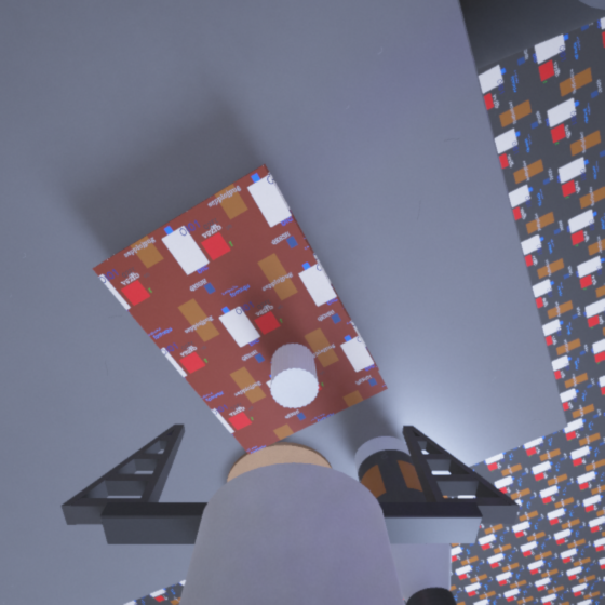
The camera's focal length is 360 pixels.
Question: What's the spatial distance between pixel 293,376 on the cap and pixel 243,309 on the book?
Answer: About 55 millimeters.

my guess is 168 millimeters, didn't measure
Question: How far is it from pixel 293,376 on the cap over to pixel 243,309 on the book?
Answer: Estimated: 55 millimeters.

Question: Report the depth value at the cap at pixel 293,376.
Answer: Somewhere near 222 millimeters.

